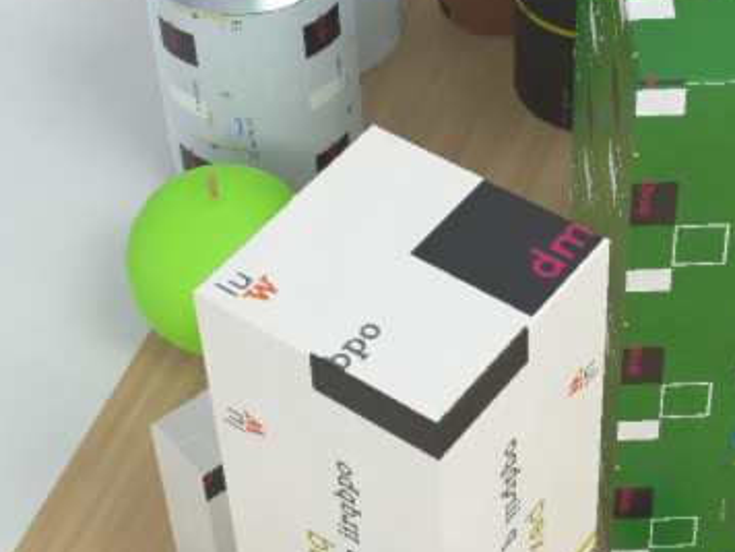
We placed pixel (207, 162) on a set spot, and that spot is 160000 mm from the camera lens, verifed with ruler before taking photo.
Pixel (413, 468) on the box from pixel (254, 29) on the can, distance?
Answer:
264 mm
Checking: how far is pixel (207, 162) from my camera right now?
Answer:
That 160000 mm doesn't fit this picture. I'd estimate 731 mm.
